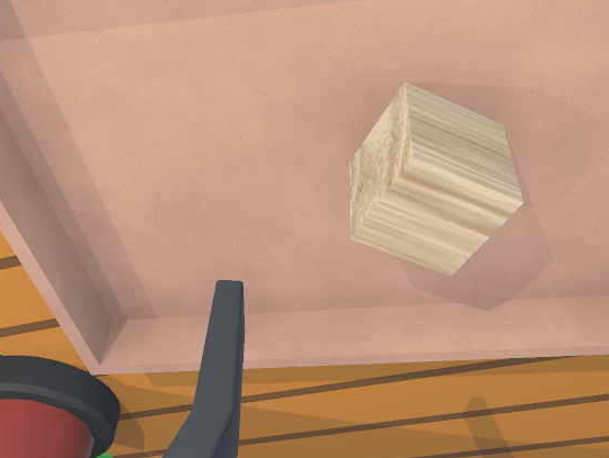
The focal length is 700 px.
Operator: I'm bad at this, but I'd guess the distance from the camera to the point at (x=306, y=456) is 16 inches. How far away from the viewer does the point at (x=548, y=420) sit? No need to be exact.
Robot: 16 inches
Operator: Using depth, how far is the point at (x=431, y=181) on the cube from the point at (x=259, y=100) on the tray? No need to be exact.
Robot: 3 inches
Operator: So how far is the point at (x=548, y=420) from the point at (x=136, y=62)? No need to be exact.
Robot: 12 inches
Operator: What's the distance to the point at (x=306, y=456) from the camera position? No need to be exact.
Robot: 17 inches
